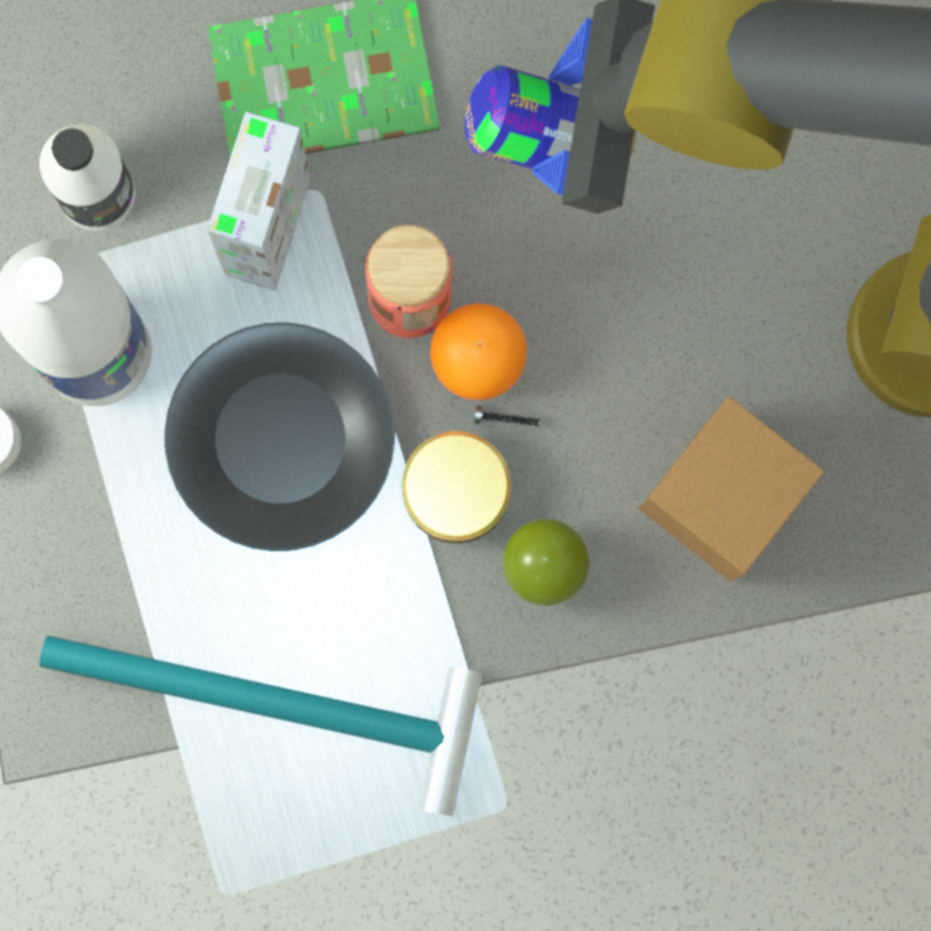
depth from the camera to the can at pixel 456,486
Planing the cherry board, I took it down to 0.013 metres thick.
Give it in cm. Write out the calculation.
Real span ≈ 8.4 cm
Edges: (402, 487), (511, 487)
Apparent span = 511 − 402 = 109 px
Focal length ≈ 2510 px
Depth = focal length × real span ÷ apparent span = 2510 × 8.4 ÷ 109 = 193.4 cm
